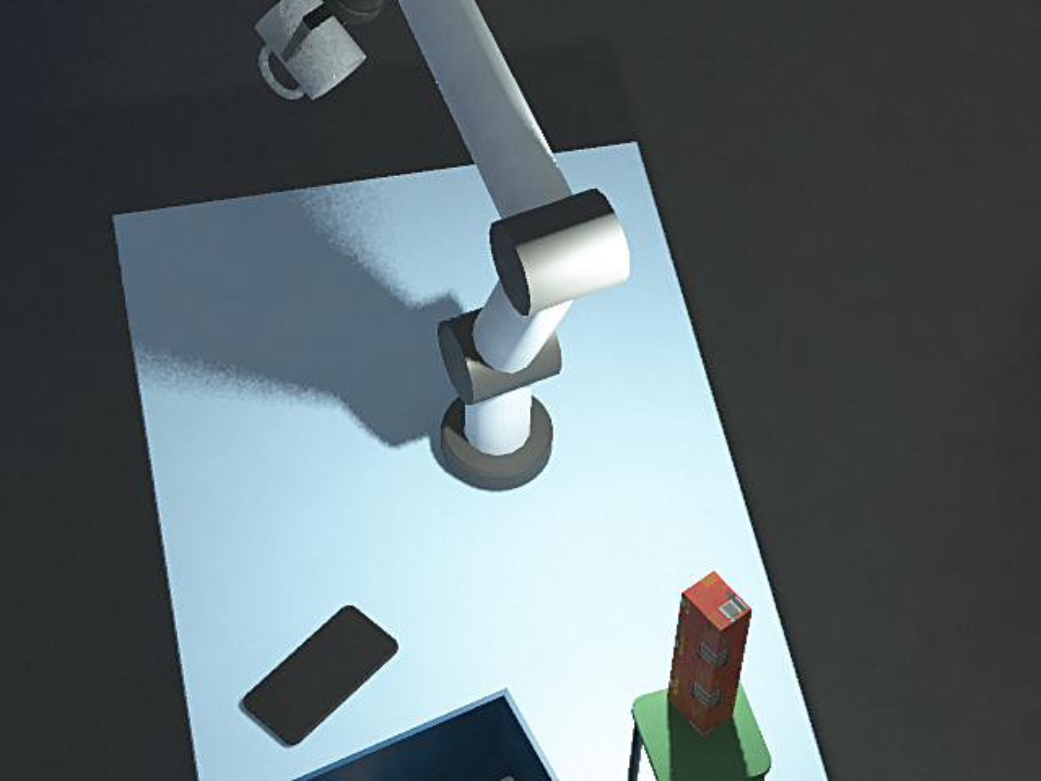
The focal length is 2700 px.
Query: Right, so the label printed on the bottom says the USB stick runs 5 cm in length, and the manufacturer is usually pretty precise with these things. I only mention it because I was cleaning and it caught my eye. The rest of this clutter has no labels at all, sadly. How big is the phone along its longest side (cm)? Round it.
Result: 16
